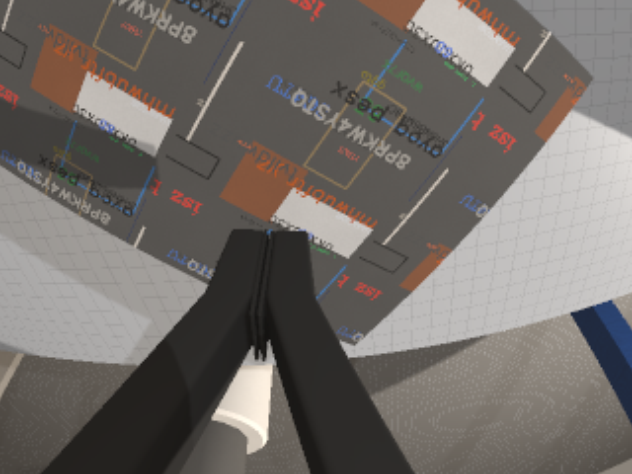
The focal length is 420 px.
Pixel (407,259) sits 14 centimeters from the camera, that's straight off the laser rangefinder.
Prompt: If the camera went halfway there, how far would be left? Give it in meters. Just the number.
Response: 0.07

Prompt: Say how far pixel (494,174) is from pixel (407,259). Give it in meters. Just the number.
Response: 0.04

